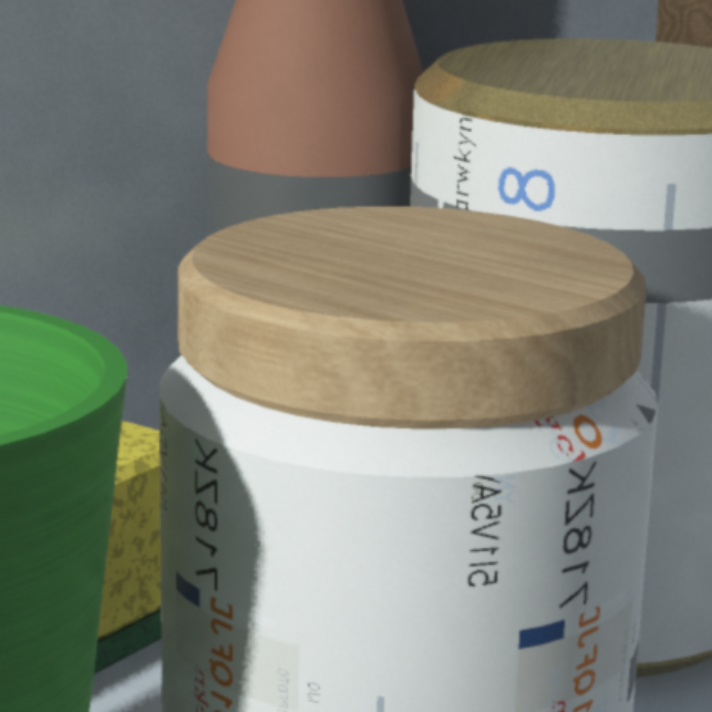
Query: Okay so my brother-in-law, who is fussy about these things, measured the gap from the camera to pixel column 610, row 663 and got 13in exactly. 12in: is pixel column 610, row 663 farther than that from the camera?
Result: Yes.
